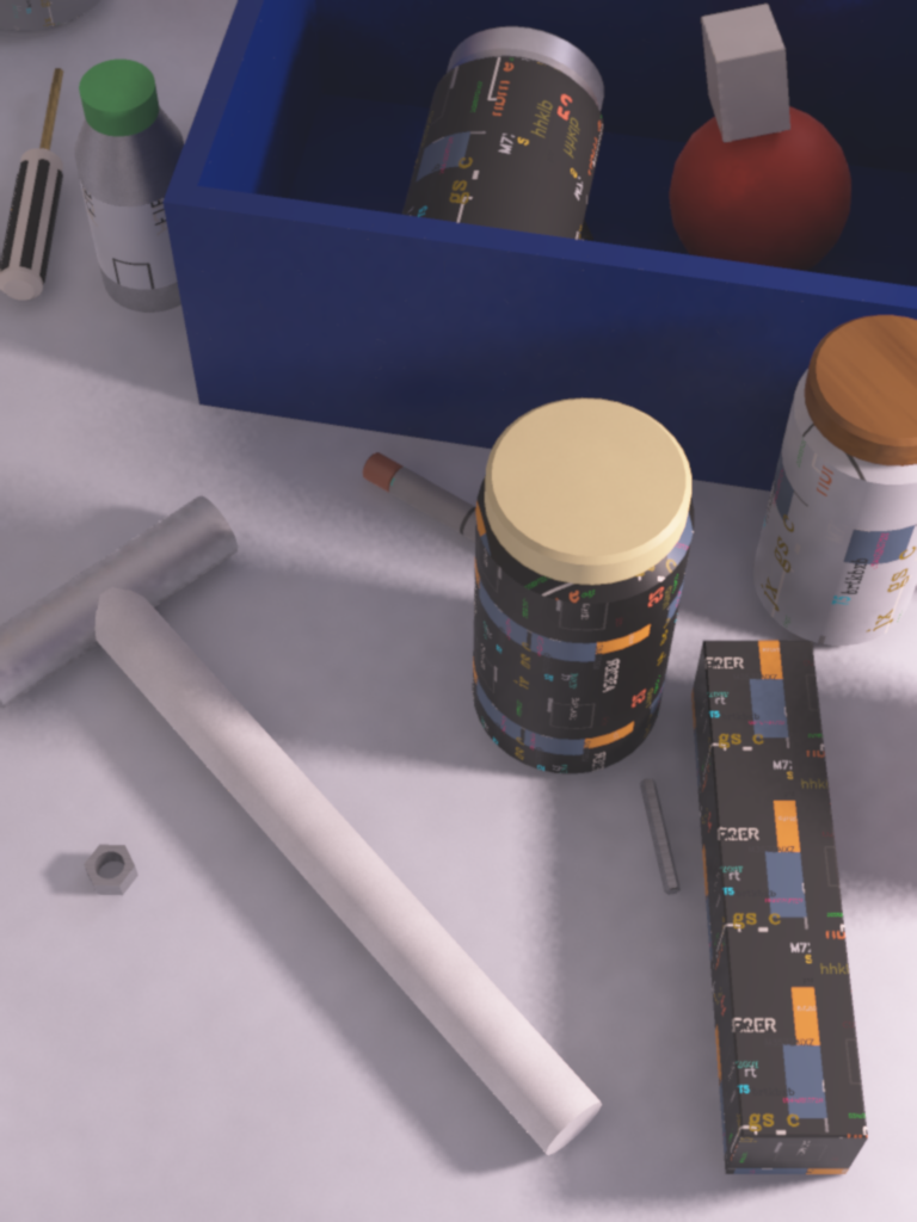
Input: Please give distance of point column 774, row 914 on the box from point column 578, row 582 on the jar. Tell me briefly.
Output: Close to 5.3 inches.
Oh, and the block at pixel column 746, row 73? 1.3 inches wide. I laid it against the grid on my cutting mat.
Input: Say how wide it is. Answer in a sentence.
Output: You said it's 1.3 inches.
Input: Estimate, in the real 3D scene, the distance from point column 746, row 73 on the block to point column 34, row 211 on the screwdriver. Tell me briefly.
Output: 12.8 inches
